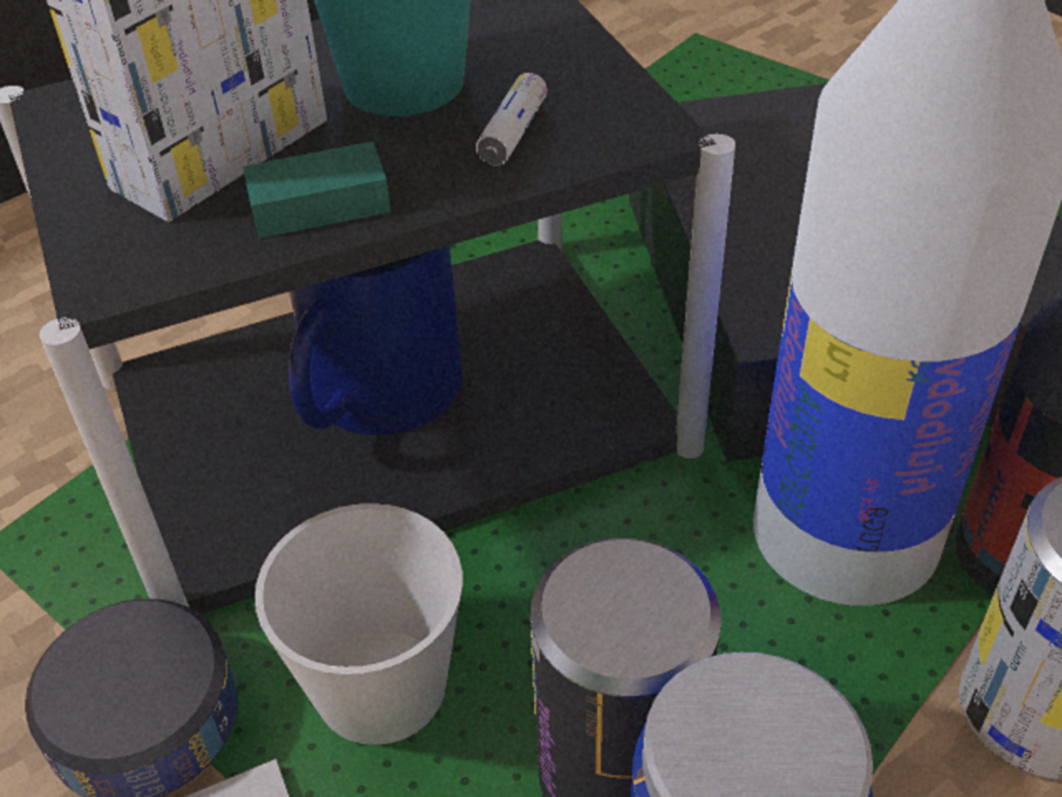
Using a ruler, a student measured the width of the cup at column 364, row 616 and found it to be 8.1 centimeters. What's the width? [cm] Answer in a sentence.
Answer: I'll go with the given 8.1 centimeters.
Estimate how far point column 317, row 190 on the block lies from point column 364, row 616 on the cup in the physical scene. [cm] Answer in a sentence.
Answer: It comes to 20 centimeters.
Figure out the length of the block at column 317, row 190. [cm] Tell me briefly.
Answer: 5.2 centimeters end to end.
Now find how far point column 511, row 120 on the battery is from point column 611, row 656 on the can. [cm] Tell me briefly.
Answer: Straight line: 22.4 centimeters.
